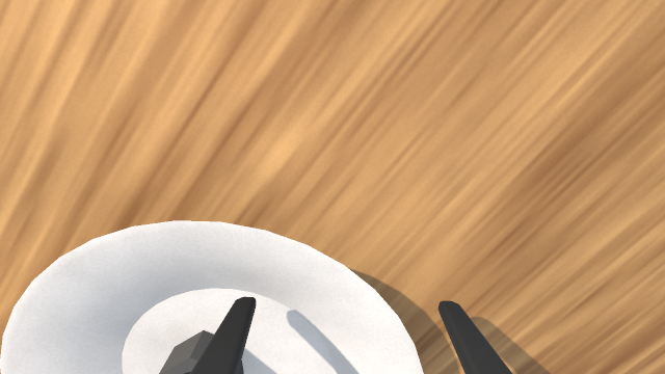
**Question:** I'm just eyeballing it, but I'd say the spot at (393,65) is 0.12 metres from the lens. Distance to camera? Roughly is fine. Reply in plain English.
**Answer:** The z-distance from the camera to the spot at (393,65) is 0.1 metres.

